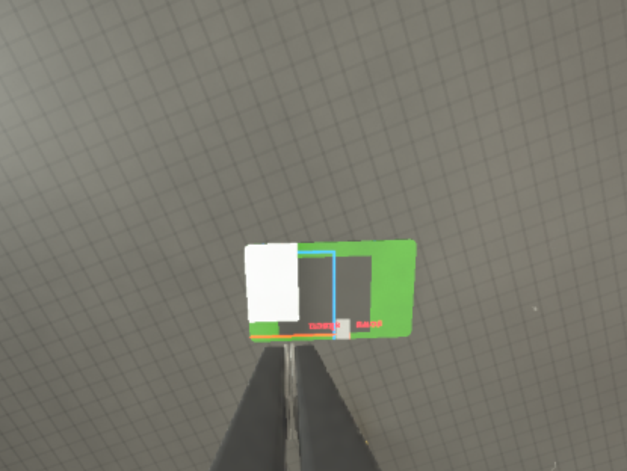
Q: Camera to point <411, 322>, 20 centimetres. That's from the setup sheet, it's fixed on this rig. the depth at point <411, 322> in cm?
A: 20cm
